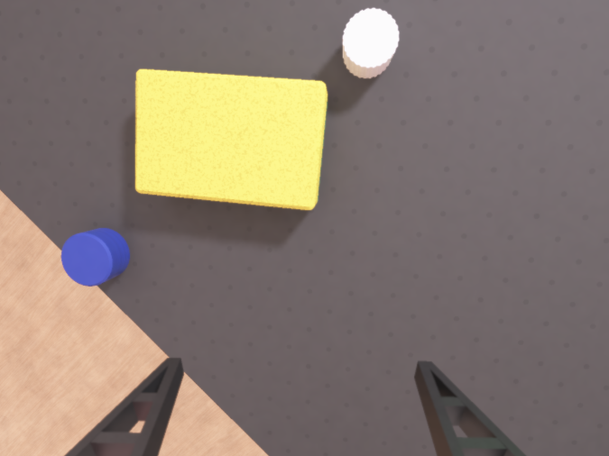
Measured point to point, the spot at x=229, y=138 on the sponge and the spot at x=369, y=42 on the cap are 8cm apart.
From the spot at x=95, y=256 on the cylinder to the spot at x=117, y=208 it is 3cm.
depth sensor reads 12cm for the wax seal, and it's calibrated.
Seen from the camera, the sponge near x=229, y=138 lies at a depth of 19cm.
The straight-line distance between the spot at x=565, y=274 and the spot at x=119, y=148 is 27cm.
